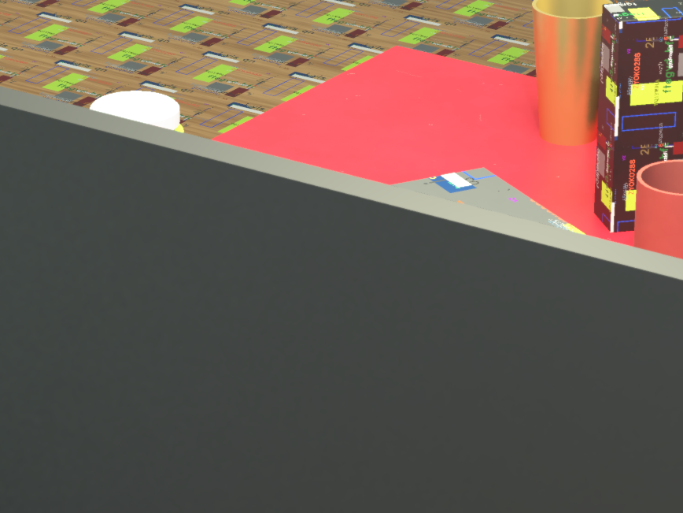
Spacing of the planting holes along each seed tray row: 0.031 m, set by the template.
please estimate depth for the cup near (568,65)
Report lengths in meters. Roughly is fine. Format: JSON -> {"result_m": 2.8}
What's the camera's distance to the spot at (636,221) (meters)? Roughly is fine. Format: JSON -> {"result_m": 2.5}
